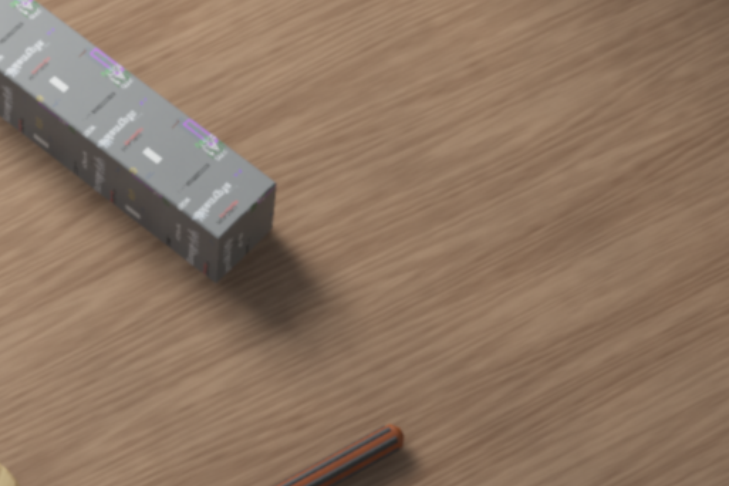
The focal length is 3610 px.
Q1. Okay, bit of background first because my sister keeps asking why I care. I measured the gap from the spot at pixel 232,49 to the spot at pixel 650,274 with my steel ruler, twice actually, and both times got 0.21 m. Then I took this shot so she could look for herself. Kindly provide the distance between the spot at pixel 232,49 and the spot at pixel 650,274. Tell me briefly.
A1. According to the information above, 0.21 m.

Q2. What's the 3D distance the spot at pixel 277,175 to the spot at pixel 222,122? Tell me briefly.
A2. Straight line: 0.04 m.

